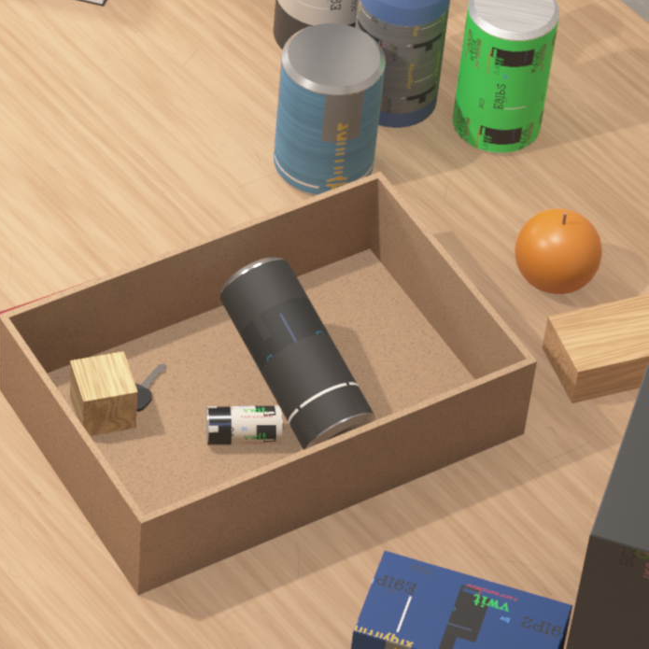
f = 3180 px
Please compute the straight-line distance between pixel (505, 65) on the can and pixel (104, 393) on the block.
0.4 metres
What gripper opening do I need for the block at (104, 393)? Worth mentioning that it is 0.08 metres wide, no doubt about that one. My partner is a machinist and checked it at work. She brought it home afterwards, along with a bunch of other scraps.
0.08 metres
